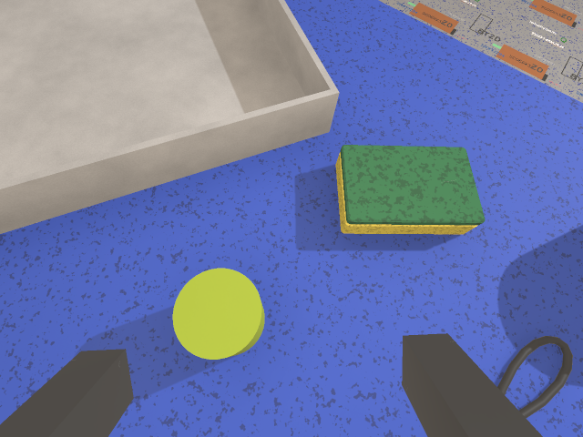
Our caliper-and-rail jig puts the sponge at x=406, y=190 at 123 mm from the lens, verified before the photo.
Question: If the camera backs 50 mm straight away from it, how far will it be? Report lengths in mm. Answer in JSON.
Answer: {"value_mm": 173}

